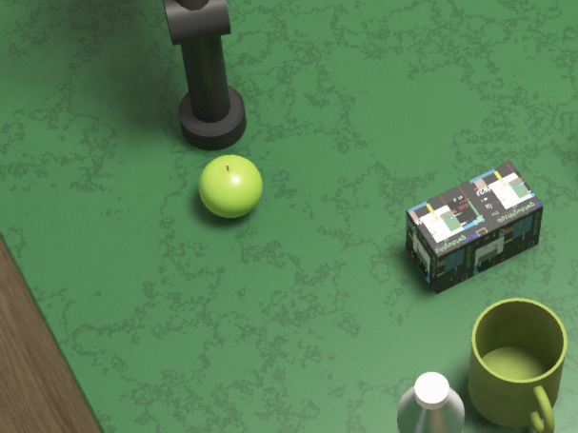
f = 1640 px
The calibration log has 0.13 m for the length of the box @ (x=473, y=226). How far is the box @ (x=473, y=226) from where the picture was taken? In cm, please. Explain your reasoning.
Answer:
True span = 13.0 cm (given)
Edges: (411, 257), (535, 196)
Span in pixels = sqrt((535 - 411)^2 + (257 - 196)^2) = 138 px
Depth = focal length * true span / span in pixels = 1640 * 13.0 / 138 = 154.5 cm
